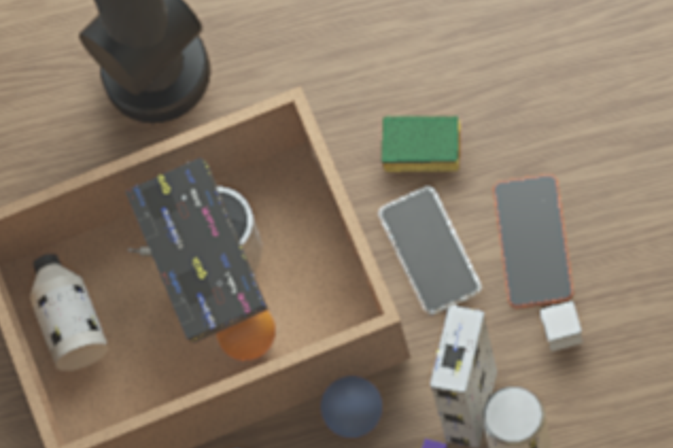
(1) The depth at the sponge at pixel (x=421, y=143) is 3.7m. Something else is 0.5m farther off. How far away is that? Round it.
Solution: 4.2m.
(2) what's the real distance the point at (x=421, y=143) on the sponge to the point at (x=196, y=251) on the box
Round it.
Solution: ~0.3m.
